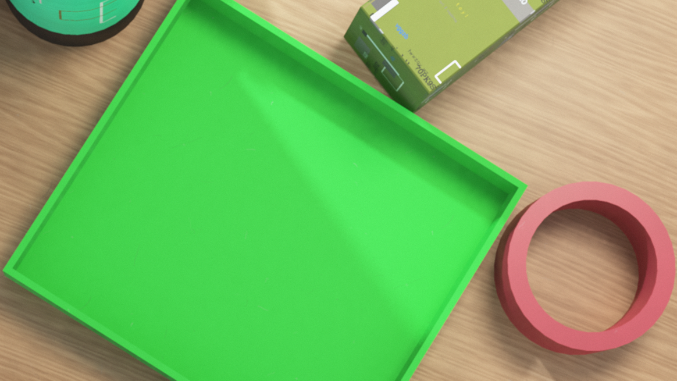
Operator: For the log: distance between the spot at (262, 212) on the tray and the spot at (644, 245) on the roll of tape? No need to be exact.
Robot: 0.2 meters
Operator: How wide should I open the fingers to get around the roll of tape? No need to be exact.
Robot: 0.1 meters
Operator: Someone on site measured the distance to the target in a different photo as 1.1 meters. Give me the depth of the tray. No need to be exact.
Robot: 1.4 meters
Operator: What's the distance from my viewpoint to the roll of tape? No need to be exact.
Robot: 1.4 meters
